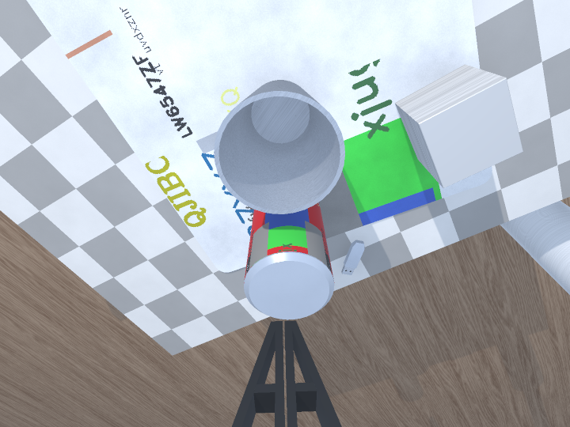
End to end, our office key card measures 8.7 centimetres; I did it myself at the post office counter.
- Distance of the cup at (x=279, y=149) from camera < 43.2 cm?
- yes
